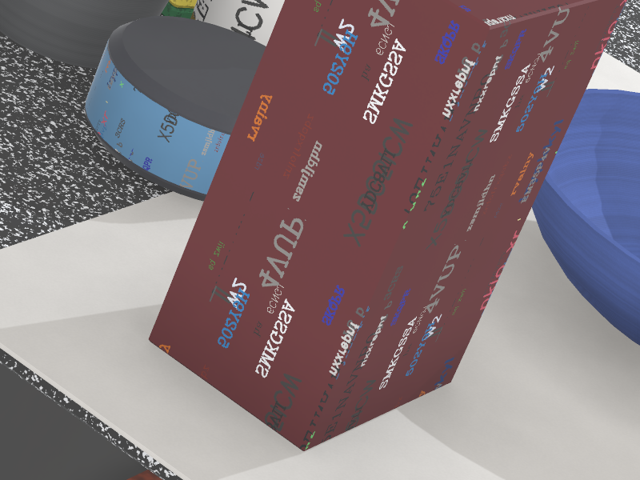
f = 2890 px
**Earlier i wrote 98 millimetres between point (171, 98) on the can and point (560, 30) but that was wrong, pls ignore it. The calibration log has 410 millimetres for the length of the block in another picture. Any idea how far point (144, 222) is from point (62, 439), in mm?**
1179

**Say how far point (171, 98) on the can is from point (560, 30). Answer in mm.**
183

